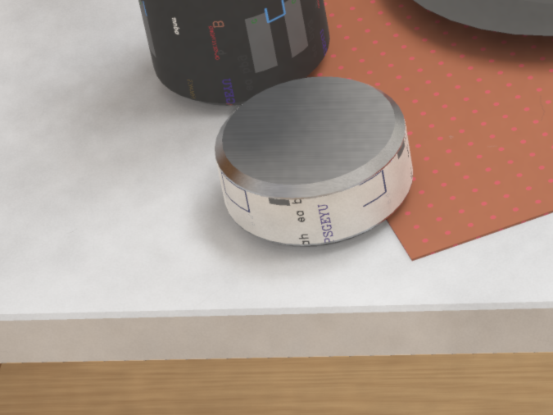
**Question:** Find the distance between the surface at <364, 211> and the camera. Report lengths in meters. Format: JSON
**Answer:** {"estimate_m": 1.26}

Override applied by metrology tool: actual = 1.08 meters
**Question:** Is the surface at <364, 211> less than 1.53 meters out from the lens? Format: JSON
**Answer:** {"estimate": true}

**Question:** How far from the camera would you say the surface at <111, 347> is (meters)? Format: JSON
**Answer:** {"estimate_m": 1.09}

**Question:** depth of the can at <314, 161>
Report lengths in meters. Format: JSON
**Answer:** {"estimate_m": 1.08}

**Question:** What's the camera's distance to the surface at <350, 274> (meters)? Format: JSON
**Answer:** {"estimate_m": 1.07}

